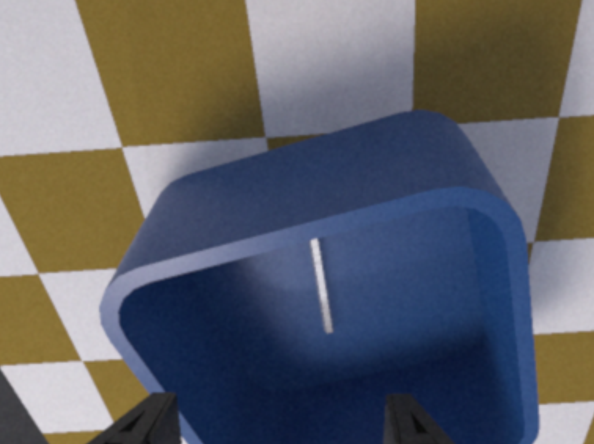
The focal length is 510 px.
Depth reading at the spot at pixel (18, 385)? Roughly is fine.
around 29 cm
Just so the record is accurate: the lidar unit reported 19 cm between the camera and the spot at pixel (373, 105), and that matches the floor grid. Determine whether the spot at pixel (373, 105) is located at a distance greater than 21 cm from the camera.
nope
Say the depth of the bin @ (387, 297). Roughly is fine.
around 23 cm
